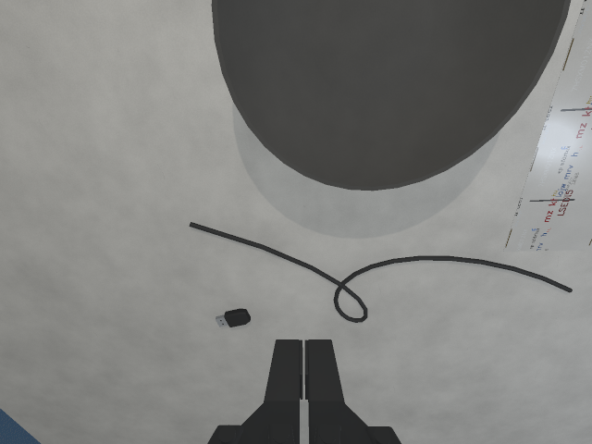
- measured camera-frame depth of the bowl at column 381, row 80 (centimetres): 21.2
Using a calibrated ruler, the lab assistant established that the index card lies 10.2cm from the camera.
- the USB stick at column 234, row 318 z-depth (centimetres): 31.9
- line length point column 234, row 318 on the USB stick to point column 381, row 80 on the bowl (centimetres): 26.2
